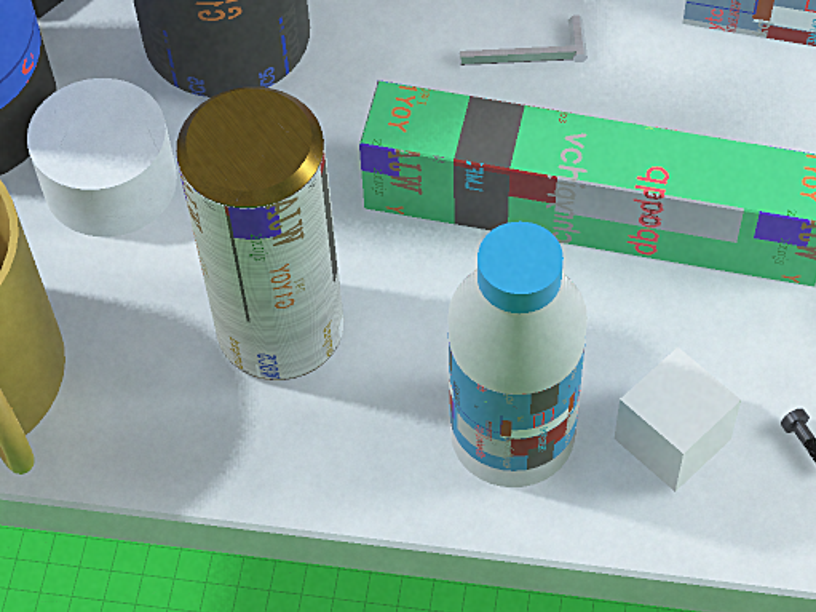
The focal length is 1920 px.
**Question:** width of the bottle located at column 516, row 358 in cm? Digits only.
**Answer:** 4.9

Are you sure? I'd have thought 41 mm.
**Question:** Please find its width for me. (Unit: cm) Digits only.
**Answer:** 4.9

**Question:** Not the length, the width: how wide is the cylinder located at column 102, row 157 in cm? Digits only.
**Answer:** 5.6

